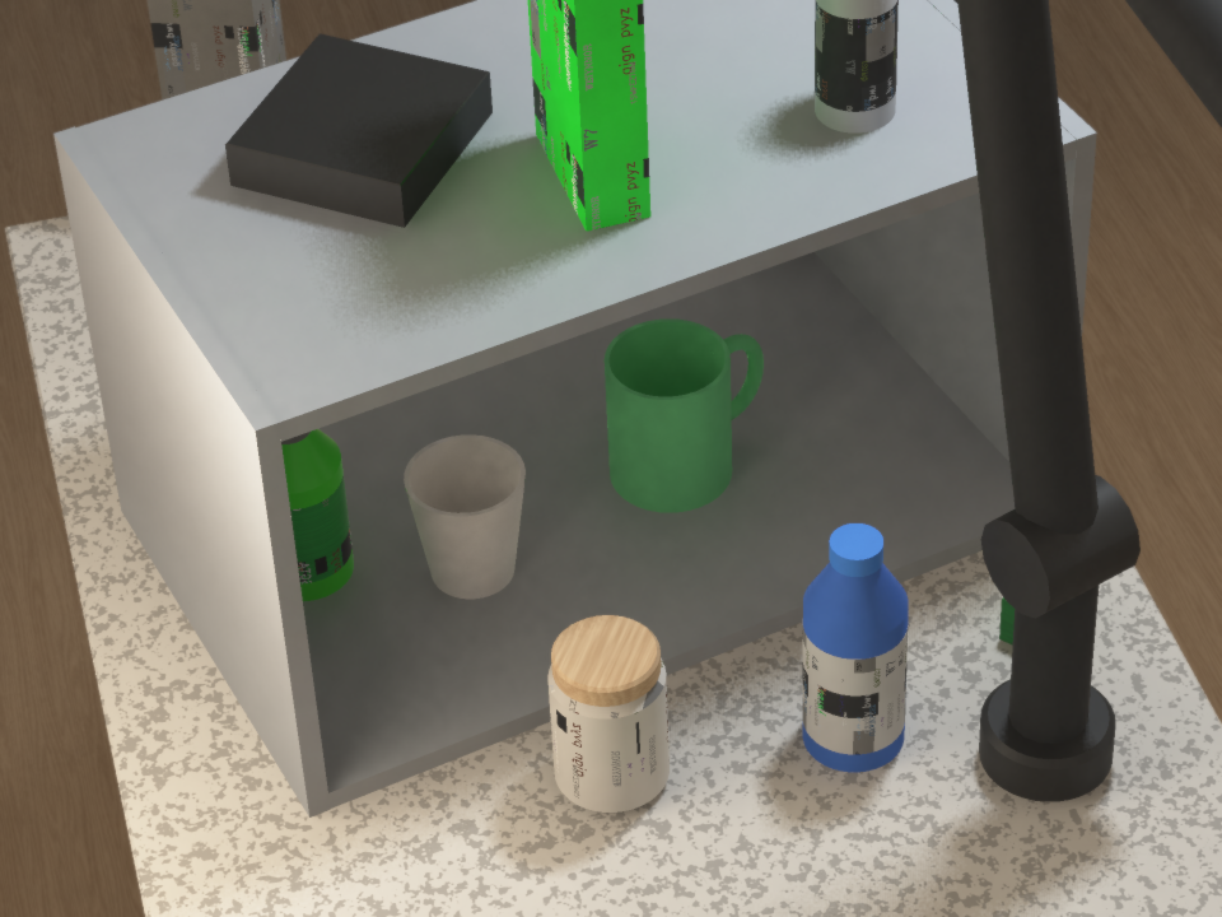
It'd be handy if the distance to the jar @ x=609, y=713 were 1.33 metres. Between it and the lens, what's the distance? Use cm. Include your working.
Real span ≈ 11.4 cm
Edges: (604, 615), (612, 811)
Apparent span = √((612 − 604)² + (811 − 615)²) = 196 px
Focal length ≈ 3390 px
Depth = focal length × real span ÷ apparent span = 3390 × 11.4 ÷ 196 = 197.2 cm
